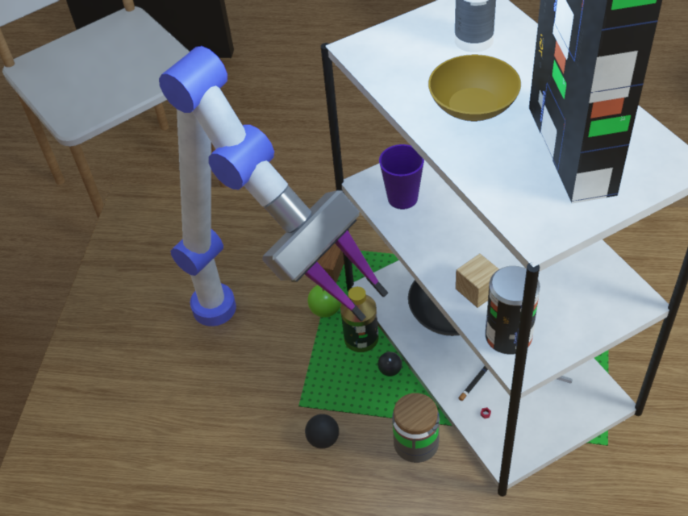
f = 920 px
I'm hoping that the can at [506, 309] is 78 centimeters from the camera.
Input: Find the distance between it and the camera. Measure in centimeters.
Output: Around 119.9 cm
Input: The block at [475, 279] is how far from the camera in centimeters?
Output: Around 131 cm
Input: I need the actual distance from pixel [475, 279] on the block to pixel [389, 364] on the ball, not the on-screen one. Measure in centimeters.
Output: Around 32.8 cm
